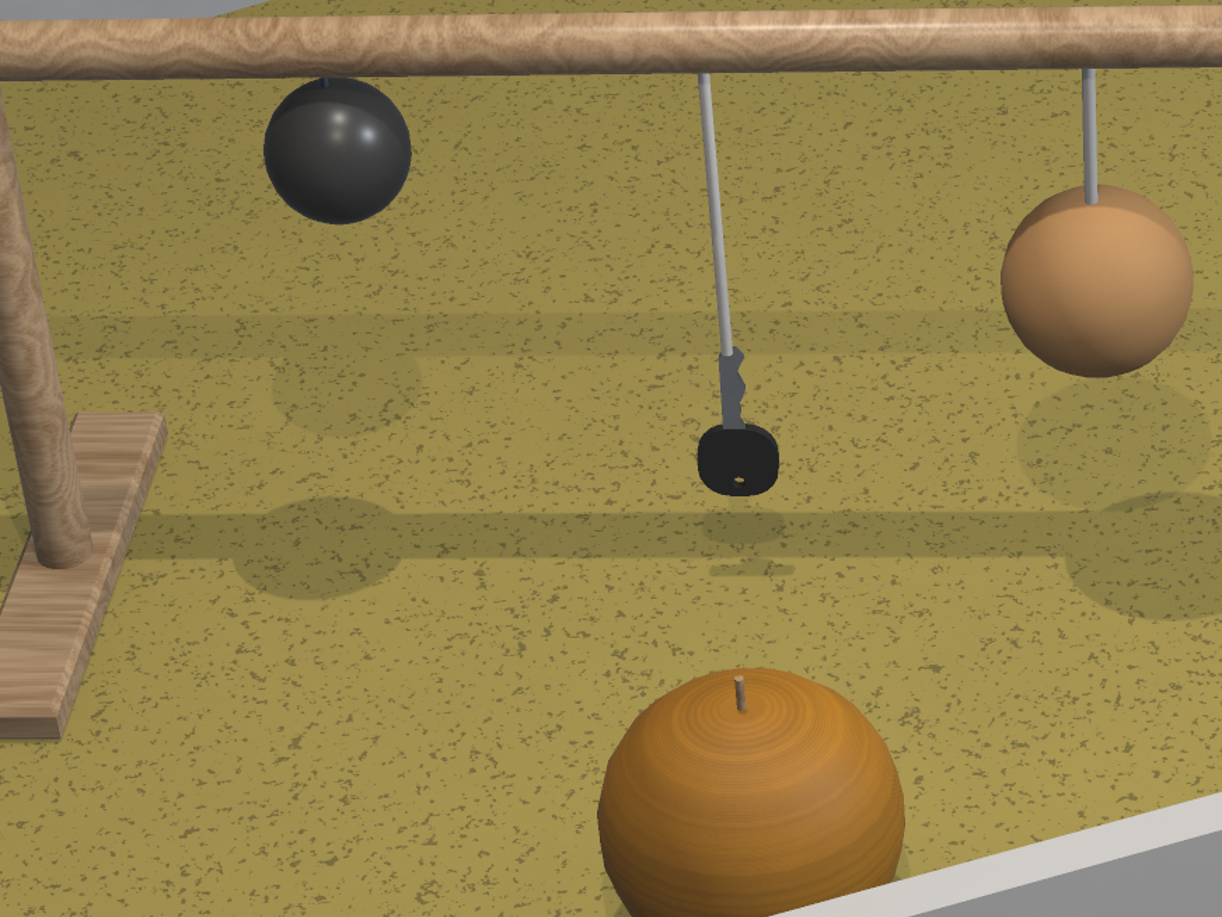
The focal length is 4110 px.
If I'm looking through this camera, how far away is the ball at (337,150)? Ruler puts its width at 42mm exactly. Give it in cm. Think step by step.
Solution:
Physical size ~ 4.2 cm (your figure)
Edge pixels: (264, 150), (411, 150)
Size in the image = 411 - 264 = 147 px
Distance = focal length * physical size / size in the image = 4110 * 4.2 / 147 = 117.4 cm
